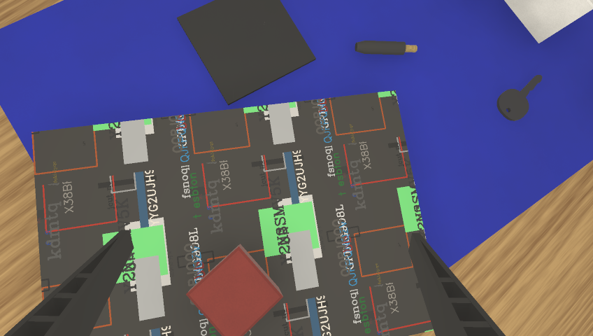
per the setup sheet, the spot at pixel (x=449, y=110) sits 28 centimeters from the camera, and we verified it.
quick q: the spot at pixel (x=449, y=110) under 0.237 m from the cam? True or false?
False.
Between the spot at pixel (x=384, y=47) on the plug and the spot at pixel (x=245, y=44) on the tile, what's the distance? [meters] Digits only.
0.1
